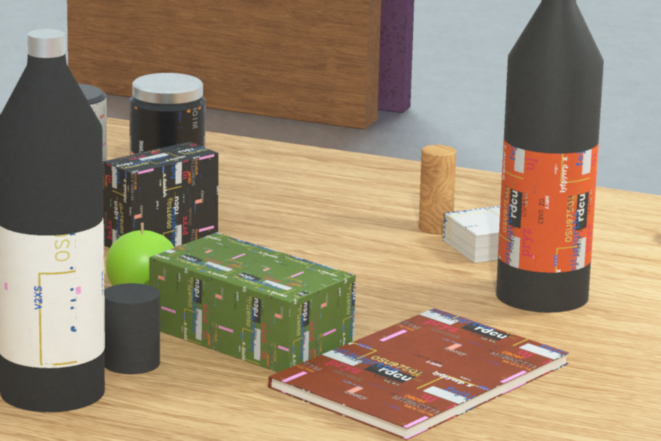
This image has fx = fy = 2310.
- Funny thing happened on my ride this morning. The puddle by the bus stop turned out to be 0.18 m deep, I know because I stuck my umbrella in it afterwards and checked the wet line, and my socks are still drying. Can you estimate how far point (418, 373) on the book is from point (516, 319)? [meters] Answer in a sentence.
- I'd say 0.19 m.
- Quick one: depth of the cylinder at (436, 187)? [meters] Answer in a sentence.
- The camera is 2.34 m from the cylinder at (436, 187).
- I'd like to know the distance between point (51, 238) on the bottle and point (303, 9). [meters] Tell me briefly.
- roughly 3.01 m
